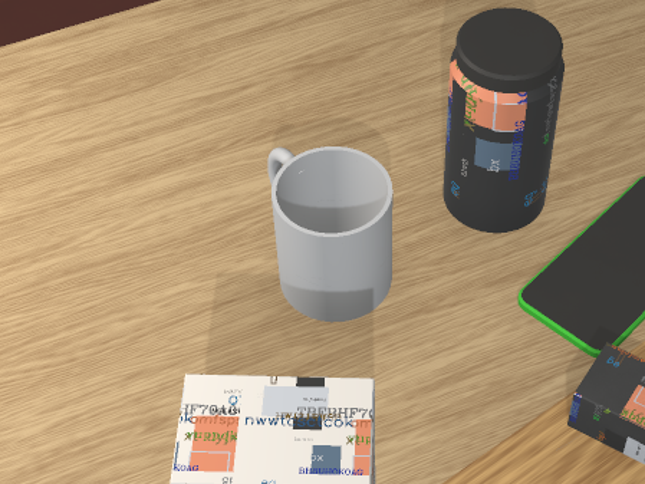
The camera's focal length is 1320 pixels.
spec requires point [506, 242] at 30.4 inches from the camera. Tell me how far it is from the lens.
36.3 inches
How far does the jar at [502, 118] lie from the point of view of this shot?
32.9 inches
